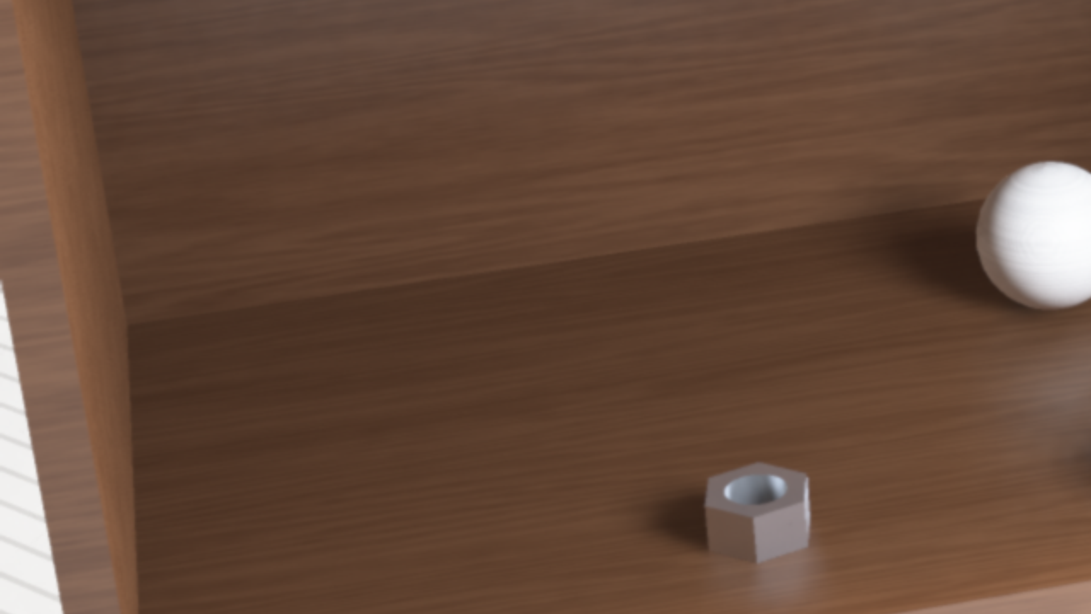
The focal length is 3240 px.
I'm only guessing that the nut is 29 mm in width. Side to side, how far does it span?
33 mm
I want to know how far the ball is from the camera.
1165 mm
